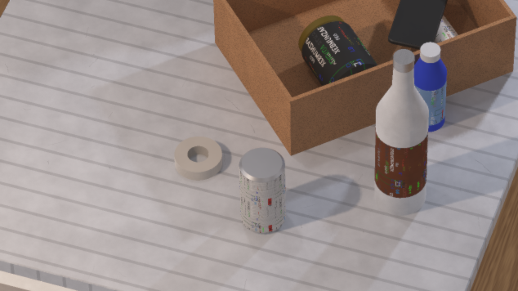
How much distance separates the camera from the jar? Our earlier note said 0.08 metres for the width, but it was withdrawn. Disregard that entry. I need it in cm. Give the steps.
True size ≈ 8.5 cm
Endpoints: (310, 67), (356, 35)
Apparent size = sqrt((356 - 310)^2 + (67 - 35)^2) = 56 px
Focal length ≈ 3190 px
Depth = focal length * true size / apparent size = 3190 * 8.5 / 56 = 484.2 cm
